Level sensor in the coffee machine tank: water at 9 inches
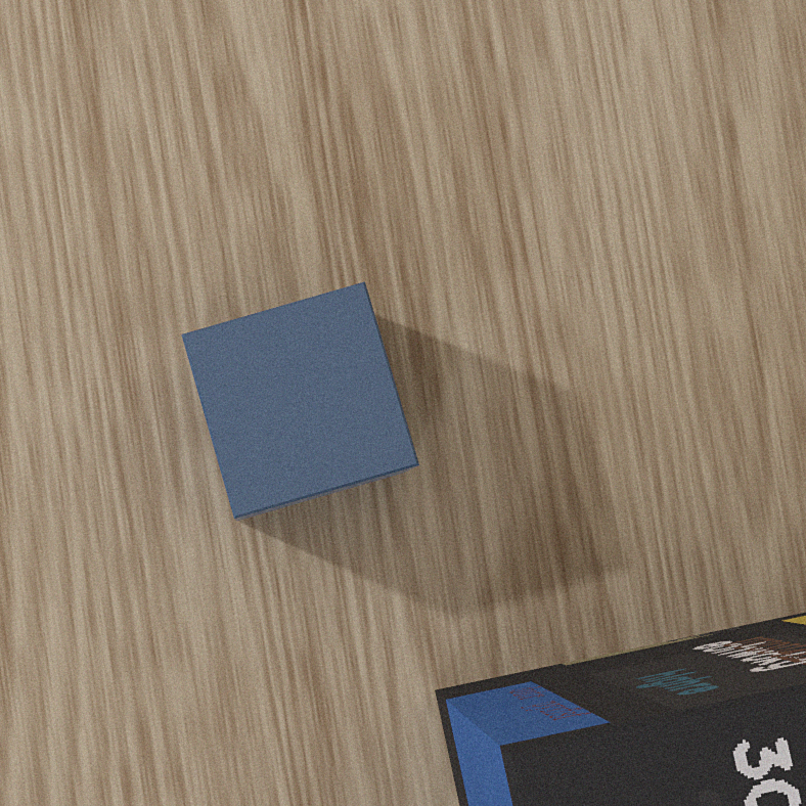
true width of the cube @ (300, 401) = 1 inch
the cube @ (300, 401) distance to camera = 9.5 inches
